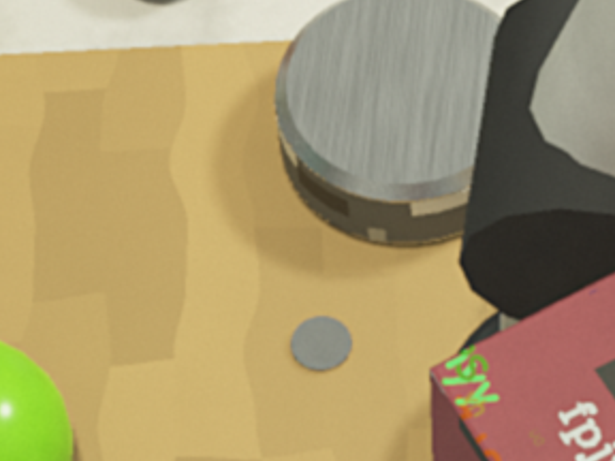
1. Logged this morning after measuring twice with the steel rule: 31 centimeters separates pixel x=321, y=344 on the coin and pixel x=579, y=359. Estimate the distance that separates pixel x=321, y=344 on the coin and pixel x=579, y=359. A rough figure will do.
31 centimeters
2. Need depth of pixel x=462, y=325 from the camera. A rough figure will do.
76 centimeters
